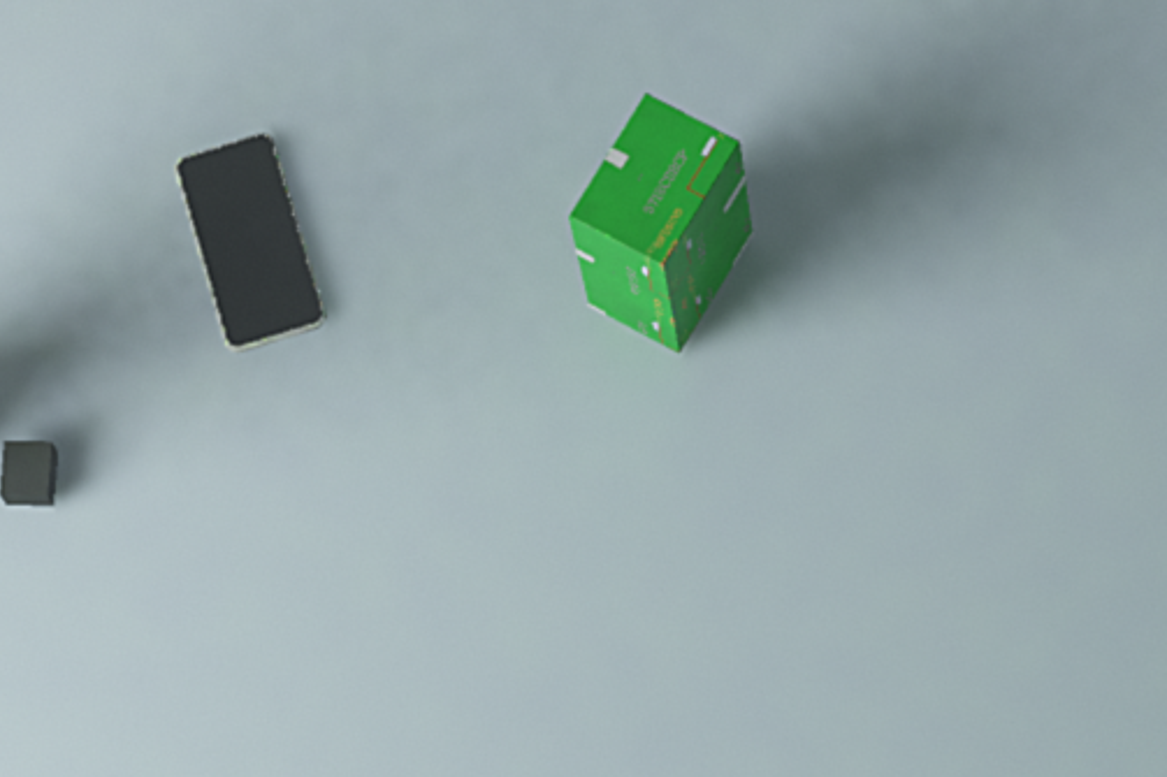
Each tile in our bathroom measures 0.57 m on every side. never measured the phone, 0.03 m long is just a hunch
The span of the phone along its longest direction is 0.14 m.
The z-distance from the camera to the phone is 3.26 m.
